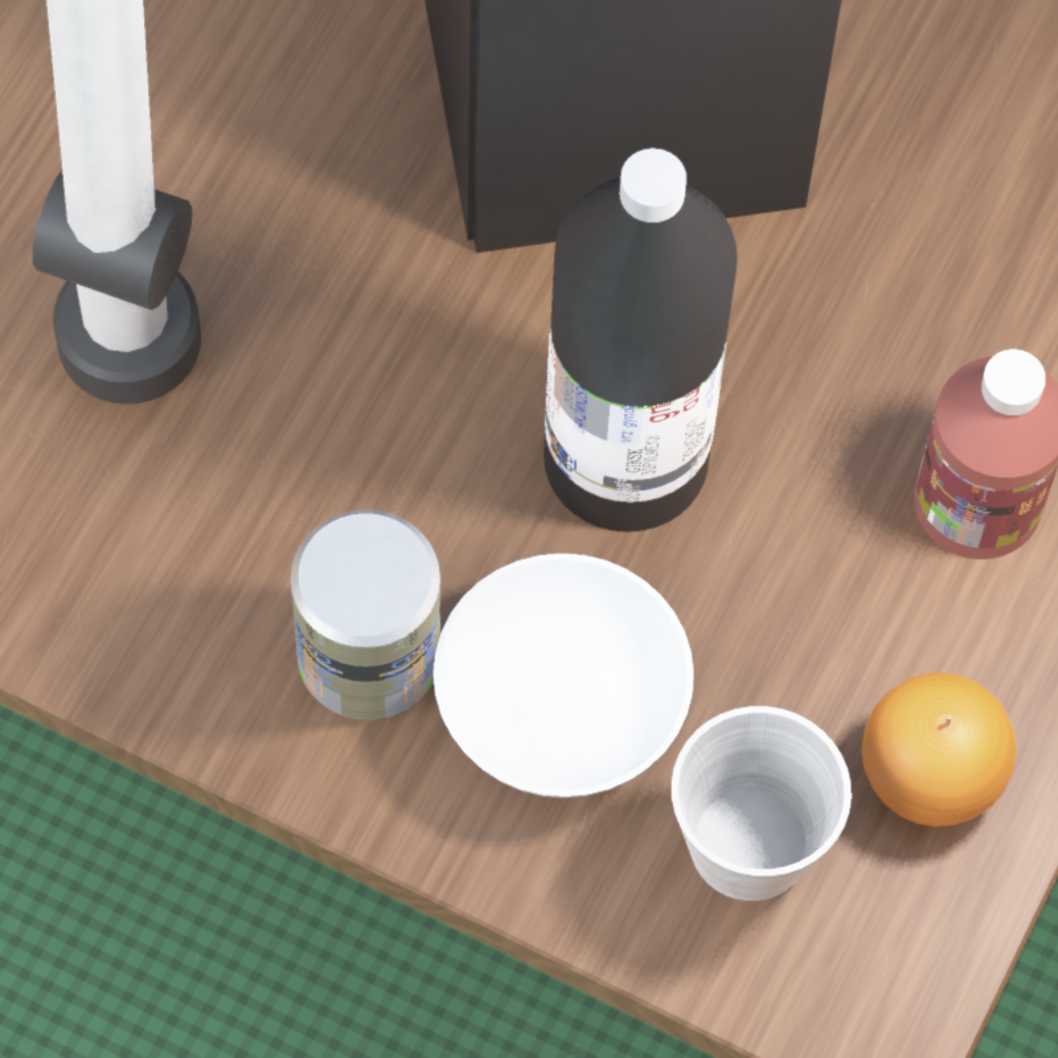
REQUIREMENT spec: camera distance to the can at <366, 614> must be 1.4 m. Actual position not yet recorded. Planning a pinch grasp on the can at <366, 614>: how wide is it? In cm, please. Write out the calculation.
Depth ≈ 202.8 cm
Endpoints: (294, 614), (439, 614)
Apparent size = 439 − 294 = 145 px
Focal length ≈ 4100 px
True size = depth × apparent size / focal length = 202.8 × 145 / 4100 = 7.2 cm
